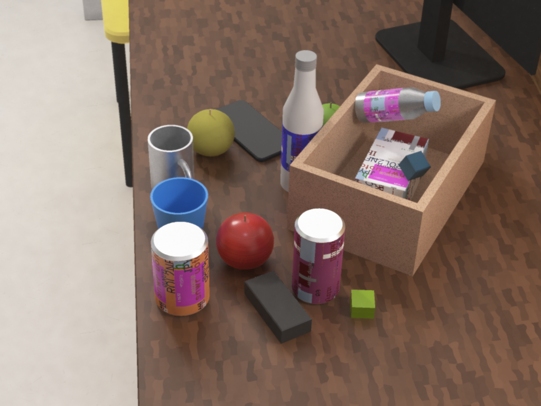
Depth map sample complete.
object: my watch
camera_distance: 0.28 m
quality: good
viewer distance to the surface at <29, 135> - 2.76 m
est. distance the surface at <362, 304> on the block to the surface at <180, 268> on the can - 0.25 m
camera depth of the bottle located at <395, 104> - 1.49 m
